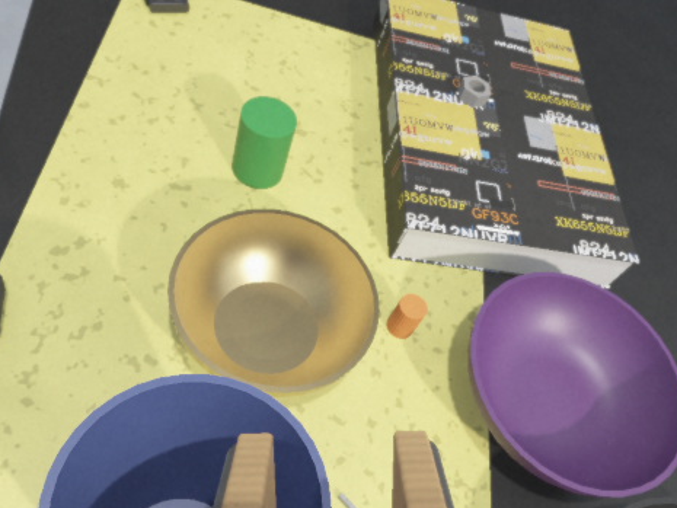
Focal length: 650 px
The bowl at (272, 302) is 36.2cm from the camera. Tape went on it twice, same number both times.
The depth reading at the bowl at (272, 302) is 36.2cm.
